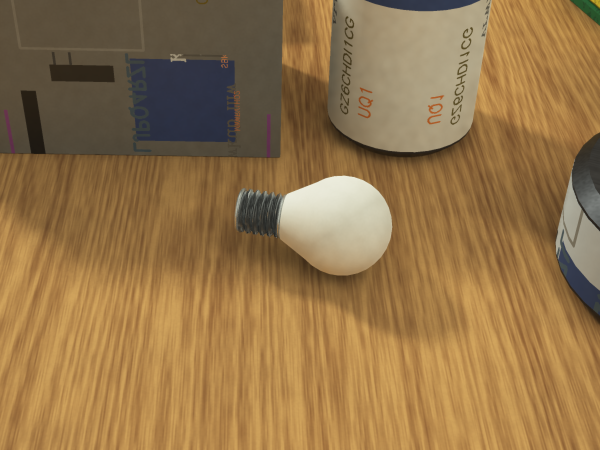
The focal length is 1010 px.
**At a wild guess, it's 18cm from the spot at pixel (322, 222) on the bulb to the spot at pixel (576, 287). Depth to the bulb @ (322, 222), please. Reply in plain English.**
Seen from the camera, the bulb @ (322, 222) lies at a depth of 28.7cm.

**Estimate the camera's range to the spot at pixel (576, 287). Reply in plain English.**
The distance from the camera to the spot at pixel (576, 287) is 29.4cm.

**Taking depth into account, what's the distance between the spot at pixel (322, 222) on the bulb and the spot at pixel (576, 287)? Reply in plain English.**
As the crow flies, the spot at pixel (322, 222) on the bulb to the spot at pixel (576, 287) is 7.7cm.

